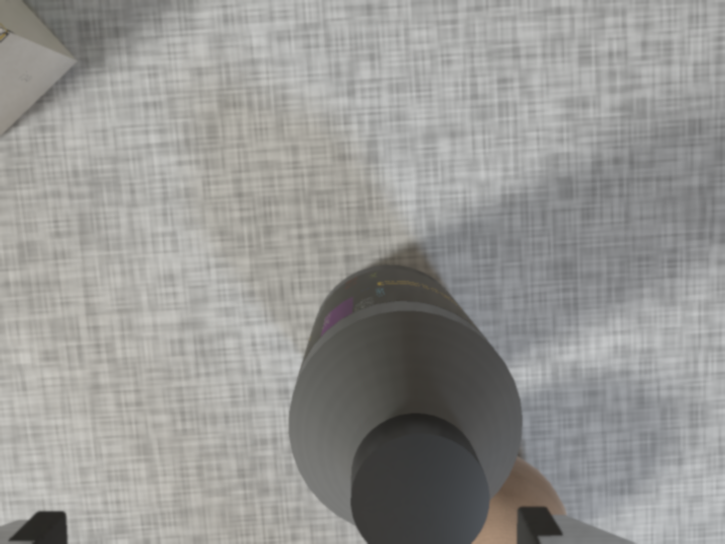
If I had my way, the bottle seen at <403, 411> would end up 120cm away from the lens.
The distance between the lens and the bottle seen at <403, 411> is 16.3cm.
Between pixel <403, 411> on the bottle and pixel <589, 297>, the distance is 15.8cm.
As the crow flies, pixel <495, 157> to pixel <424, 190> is 3.3cm.
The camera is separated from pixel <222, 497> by 30.3cm.
